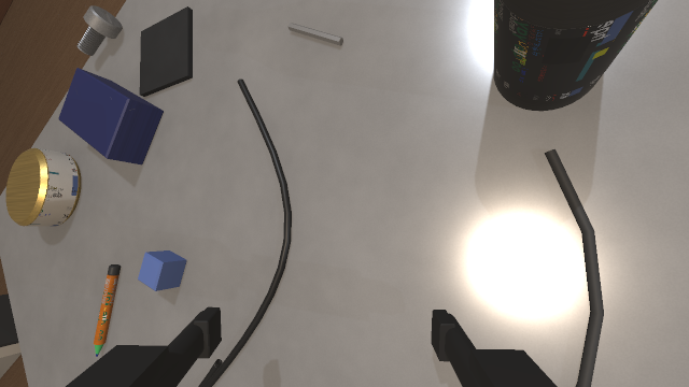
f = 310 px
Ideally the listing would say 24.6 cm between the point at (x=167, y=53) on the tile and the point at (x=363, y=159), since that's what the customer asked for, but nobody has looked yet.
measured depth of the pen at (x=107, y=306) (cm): 29.4
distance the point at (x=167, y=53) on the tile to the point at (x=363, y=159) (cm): 23.2
